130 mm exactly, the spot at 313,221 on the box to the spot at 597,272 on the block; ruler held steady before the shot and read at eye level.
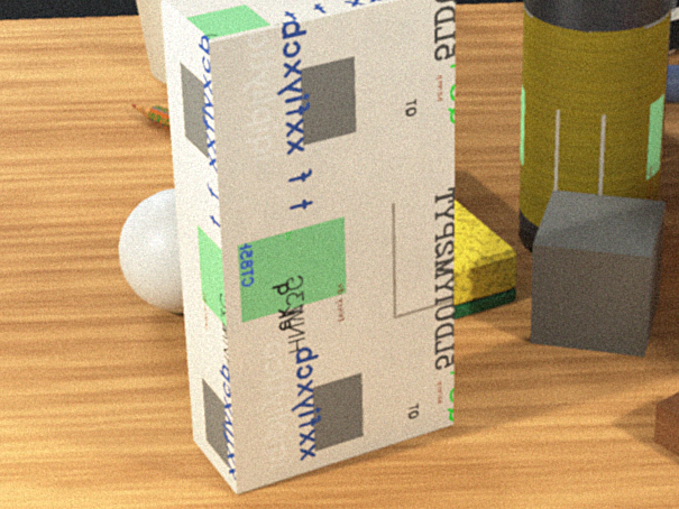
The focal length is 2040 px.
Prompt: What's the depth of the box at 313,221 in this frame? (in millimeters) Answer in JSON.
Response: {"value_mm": 613}

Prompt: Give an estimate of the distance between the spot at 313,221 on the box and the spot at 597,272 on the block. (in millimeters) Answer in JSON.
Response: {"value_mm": 130}

